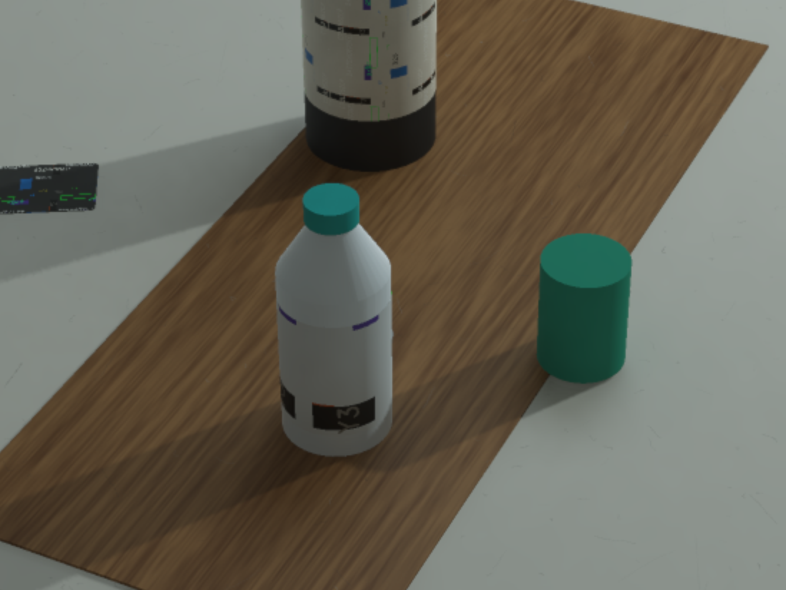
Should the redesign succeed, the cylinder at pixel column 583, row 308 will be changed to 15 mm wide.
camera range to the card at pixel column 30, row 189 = 1467 mm
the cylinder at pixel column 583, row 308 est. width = 52 mm
